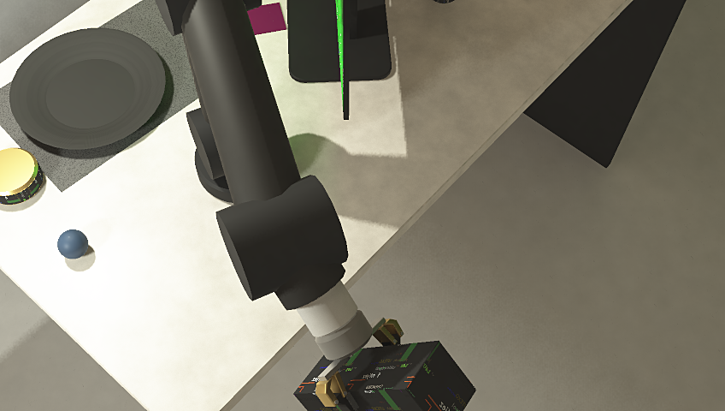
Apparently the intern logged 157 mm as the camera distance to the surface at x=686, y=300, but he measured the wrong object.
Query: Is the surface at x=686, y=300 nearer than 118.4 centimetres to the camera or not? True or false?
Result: false
